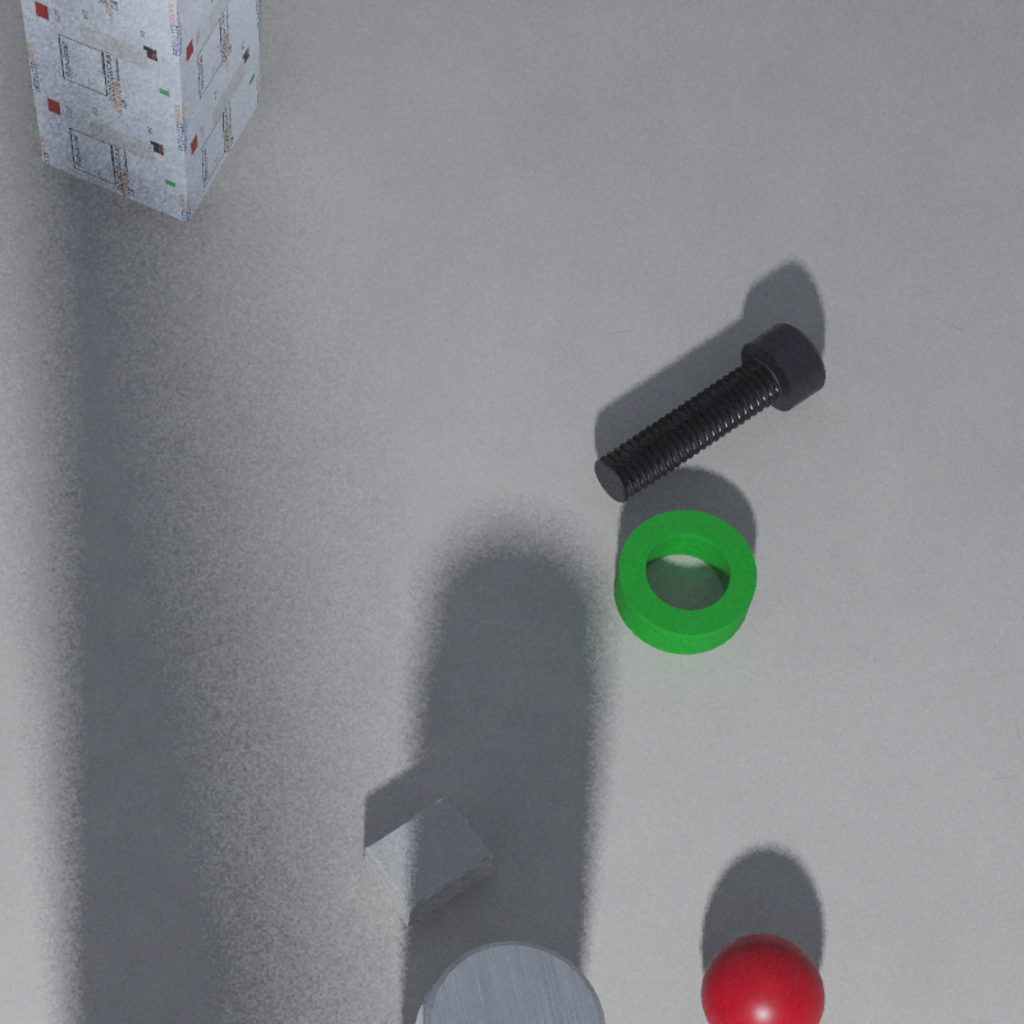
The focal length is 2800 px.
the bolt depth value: 42.7 in.
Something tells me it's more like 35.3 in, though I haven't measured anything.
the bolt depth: 42.7 in.
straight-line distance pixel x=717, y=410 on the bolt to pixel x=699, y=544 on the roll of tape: 2.1 in.
